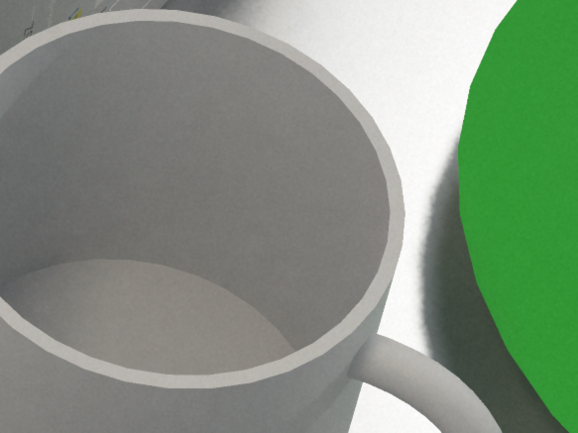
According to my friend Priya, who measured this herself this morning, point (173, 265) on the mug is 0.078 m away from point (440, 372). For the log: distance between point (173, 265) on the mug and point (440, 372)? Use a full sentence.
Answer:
Measured in 3D, the distance from point (173, 265) on the mug to point (440, 372) is 0.078 m.
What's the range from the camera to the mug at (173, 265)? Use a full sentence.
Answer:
The scene depth at the mug at (173, 265) is 0.6 m.
